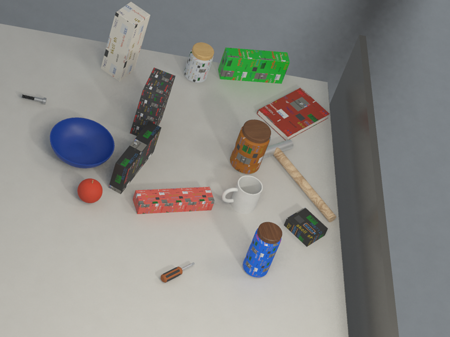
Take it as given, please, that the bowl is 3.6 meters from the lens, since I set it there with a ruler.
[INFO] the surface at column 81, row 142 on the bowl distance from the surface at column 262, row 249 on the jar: 0.53 meters
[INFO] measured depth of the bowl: 3.6 meters
